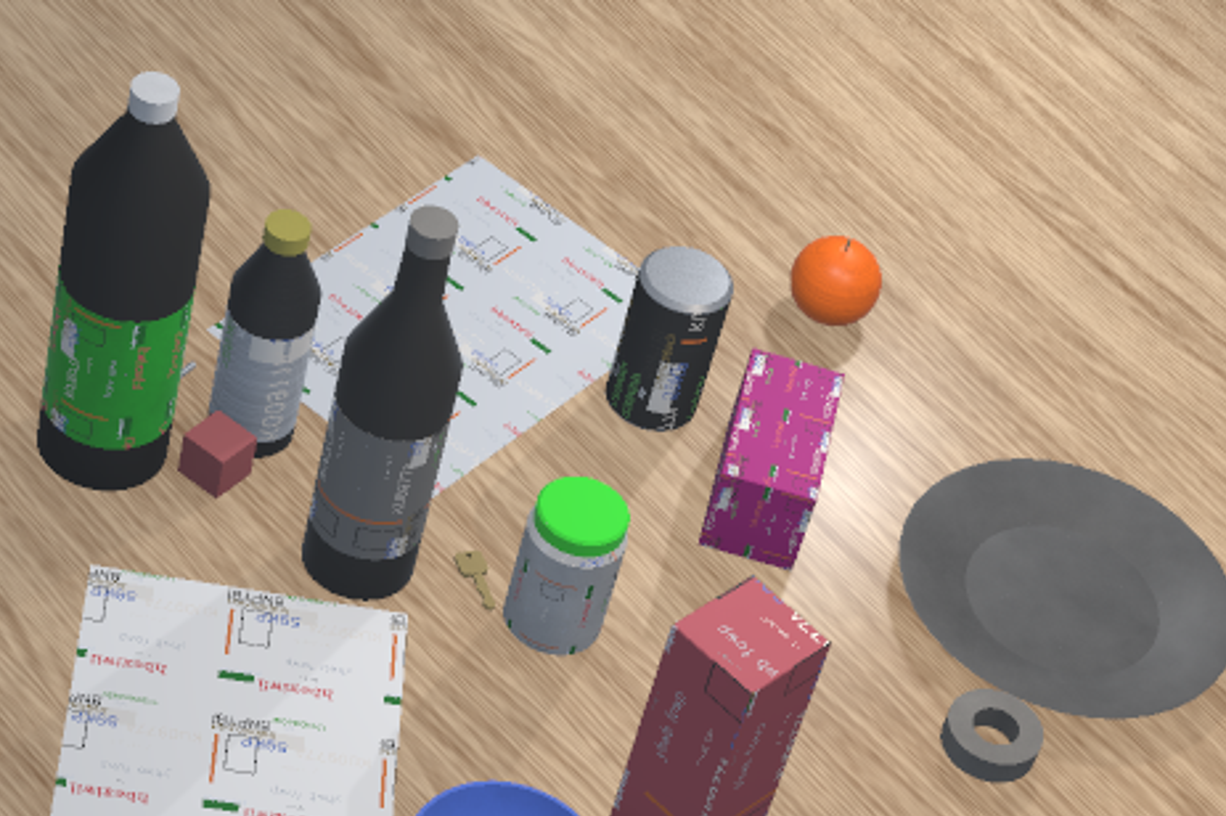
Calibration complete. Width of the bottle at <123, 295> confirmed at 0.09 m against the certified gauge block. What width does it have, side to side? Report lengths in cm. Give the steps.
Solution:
Real size: about 9.0 cm (from the question)
Answer: 9.0 cm
